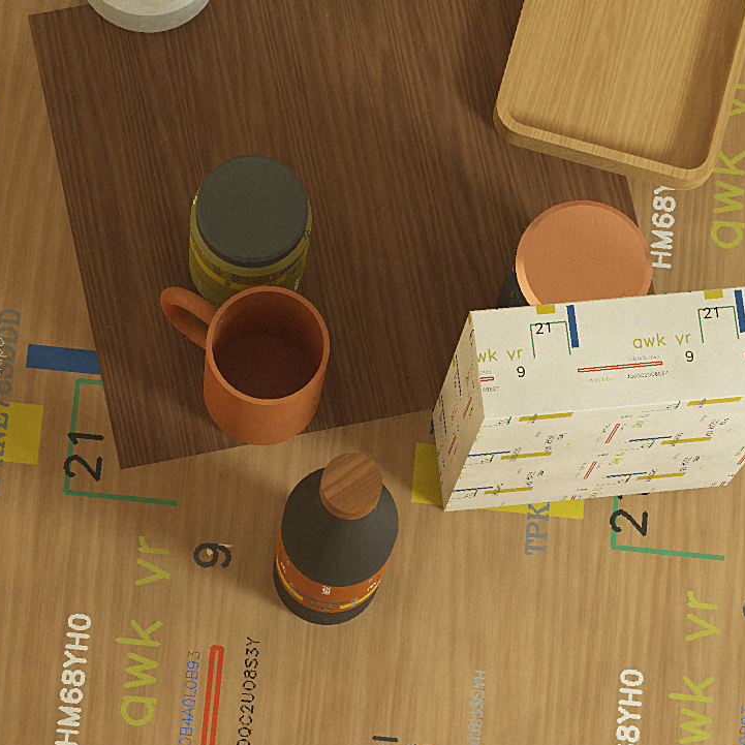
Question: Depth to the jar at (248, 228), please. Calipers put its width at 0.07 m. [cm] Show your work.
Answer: True span ≈ 7.0 cm (your figure)
Edges: (190, 231), (310, 231)
Span in pixels = 310 − 190 = 120 px
Focal length ≈ 3160 px
Distance = focal length × true span / span in pixels = 3160 × 7.0 / 120 = 184.3 cm
